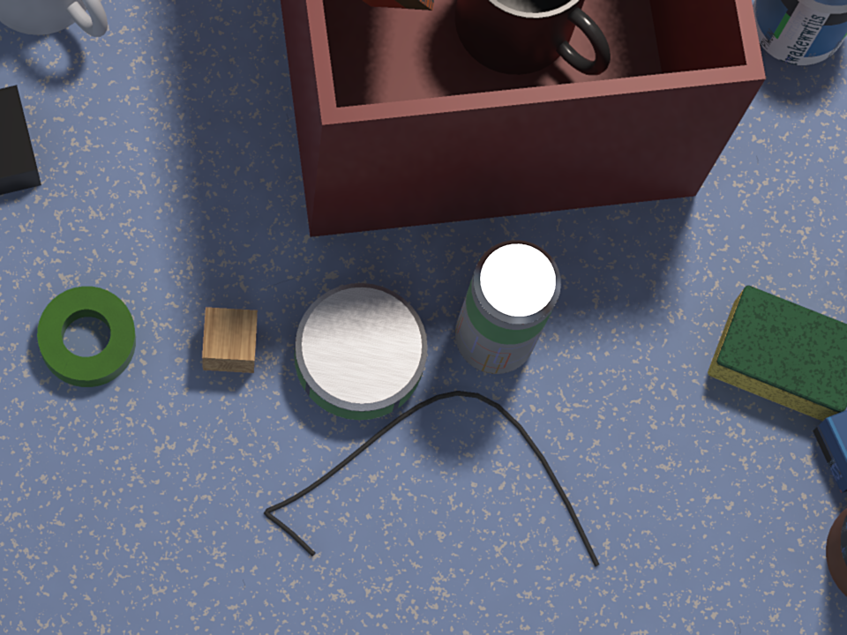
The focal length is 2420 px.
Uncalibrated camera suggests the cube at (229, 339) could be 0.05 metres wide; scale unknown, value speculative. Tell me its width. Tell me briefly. The width across the cube at (229, 339) works out to 0.03 metres.
